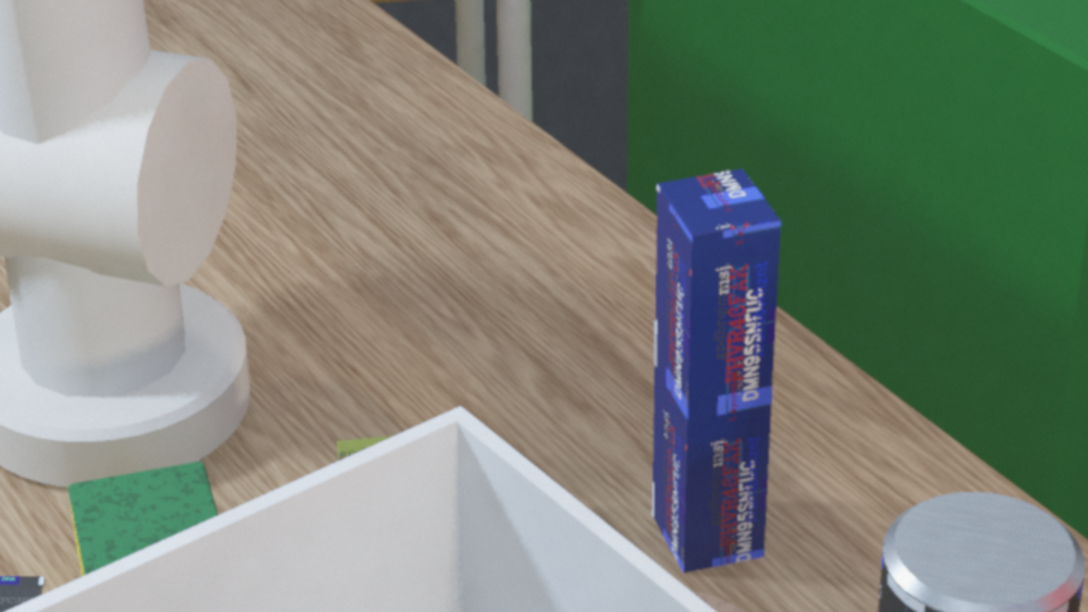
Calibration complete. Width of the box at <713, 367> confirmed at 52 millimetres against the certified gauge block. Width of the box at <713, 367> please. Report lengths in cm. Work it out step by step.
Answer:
Real size ≈ 5.2 cm (your figure)
There's nothing to calculate: the width is 5.2 cm.
